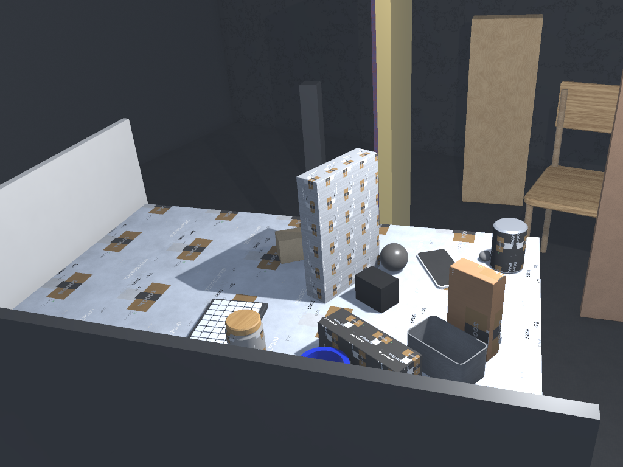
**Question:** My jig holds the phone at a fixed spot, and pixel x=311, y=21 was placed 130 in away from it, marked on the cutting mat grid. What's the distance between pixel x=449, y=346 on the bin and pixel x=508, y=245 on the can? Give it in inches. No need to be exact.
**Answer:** 10 in.

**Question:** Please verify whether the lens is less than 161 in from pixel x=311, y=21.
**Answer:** Yep.

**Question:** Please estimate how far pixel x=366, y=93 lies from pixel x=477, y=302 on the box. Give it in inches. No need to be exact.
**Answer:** 104 in.

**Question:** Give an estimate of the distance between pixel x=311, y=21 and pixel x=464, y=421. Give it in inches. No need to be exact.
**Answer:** 124 in.

